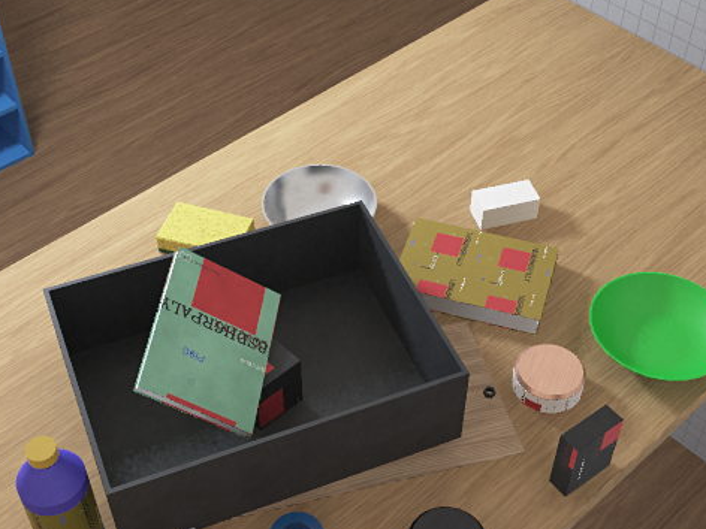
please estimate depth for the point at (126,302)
About 1327mm
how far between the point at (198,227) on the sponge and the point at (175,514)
About 454mm
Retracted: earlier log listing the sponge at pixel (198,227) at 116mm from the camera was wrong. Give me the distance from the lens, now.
About 1475mm
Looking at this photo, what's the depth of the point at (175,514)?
About 1146mm
